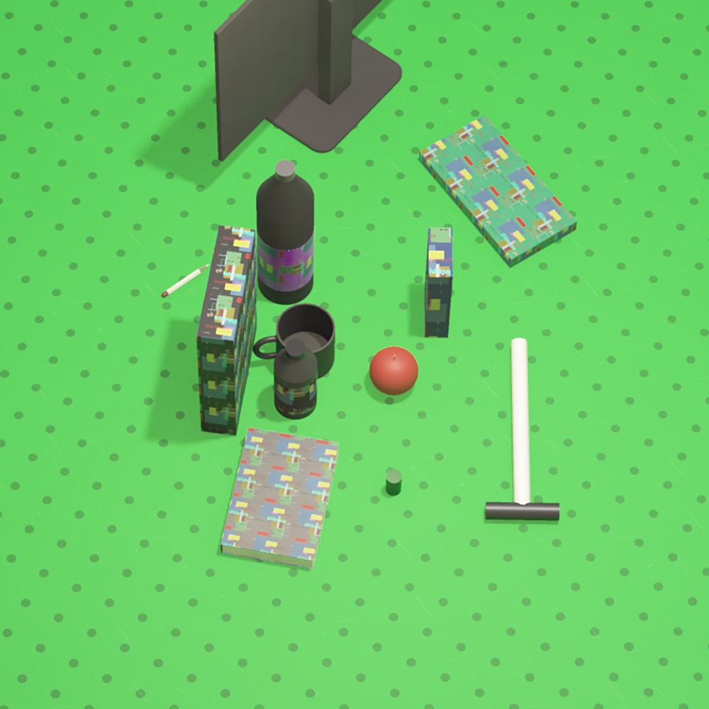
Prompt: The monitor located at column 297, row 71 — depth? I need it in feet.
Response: About 16.6 ft.

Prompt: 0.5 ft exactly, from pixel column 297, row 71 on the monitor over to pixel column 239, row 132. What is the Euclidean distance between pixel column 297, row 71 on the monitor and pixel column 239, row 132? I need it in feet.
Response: The stated value is 0.5 ft.

